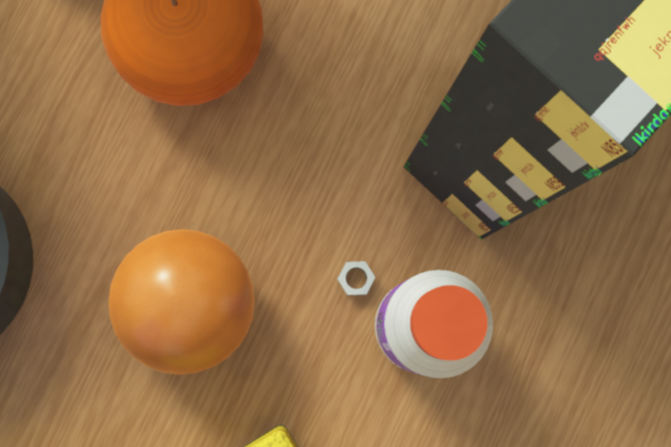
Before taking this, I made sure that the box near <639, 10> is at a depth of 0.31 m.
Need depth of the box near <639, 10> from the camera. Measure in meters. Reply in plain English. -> That's 0.31 m.
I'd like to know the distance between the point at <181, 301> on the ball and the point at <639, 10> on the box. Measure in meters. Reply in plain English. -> Straight line: 0.254 m.
